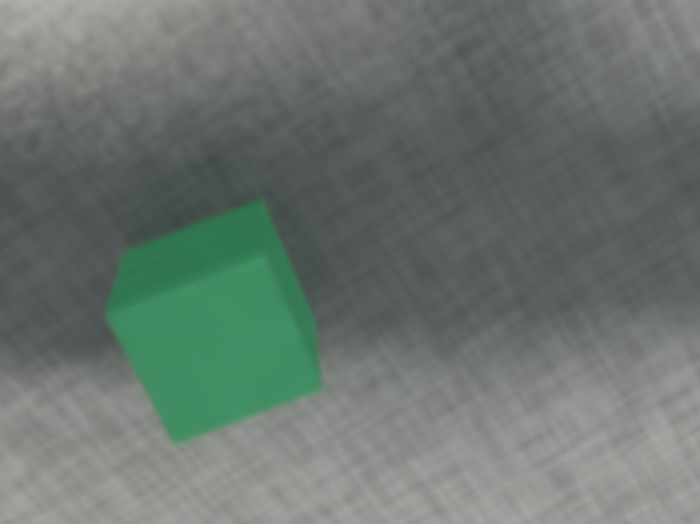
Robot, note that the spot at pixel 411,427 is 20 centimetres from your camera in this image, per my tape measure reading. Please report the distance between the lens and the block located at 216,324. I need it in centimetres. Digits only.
15.6
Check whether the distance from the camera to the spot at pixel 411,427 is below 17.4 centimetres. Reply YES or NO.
NO
